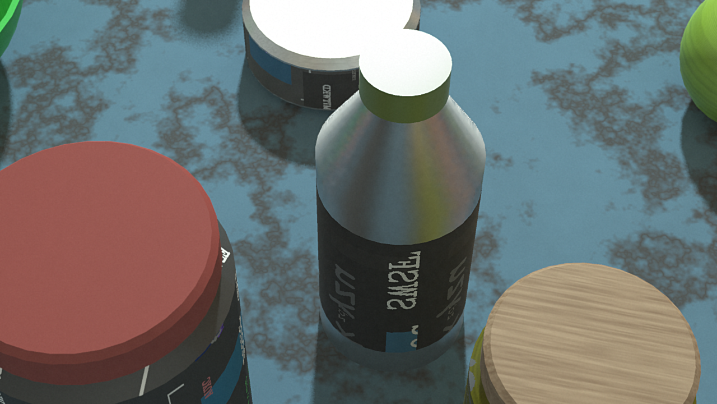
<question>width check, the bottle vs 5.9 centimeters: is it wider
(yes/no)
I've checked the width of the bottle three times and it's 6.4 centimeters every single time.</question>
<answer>yes</answer>
